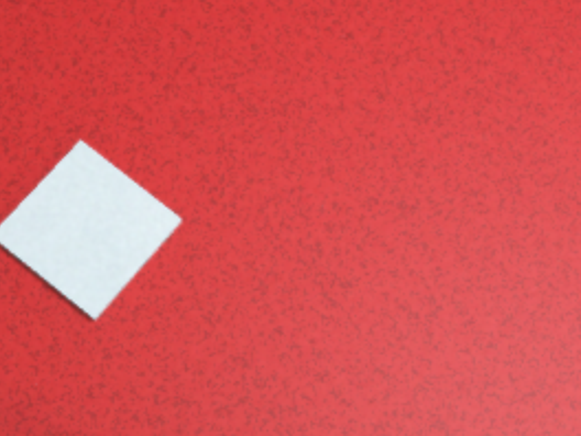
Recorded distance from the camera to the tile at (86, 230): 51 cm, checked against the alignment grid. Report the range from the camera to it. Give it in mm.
510 mm

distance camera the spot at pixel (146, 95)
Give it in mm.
~543 mm

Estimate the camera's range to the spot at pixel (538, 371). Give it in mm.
~518 mm

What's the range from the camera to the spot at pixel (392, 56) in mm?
~568 mm

